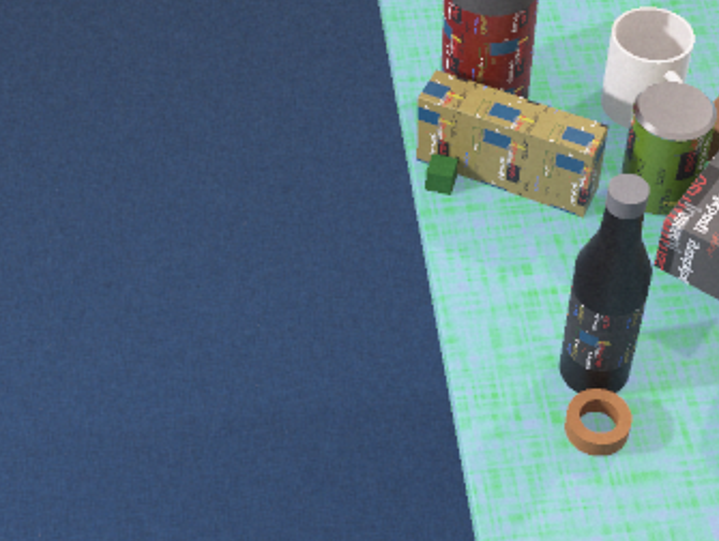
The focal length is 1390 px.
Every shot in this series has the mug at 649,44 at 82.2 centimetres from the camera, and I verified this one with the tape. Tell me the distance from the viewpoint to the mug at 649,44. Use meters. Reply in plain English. Depth: 0.822 m.
